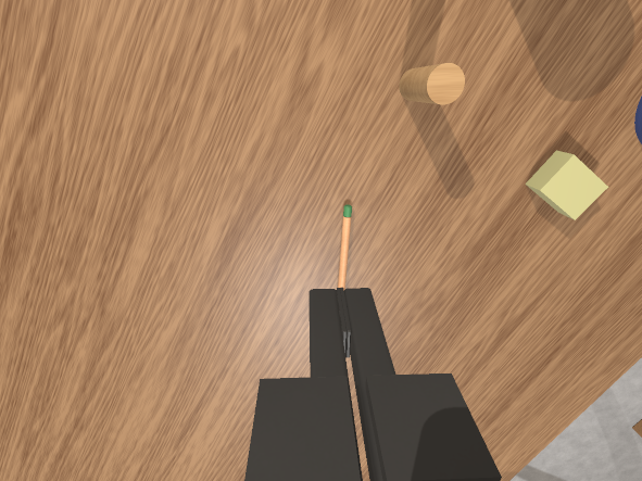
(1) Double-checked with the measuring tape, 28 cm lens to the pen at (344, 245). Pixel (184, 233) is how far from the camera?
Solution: 27.4 cm.
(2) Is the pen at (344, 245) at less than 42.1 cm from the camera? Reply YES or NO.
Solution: YES.
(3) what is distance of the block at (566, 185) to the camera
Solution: 25.9 cm.
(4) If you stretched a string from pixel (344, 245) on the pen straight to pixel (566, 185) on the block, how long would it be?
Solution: 16.9 cm.
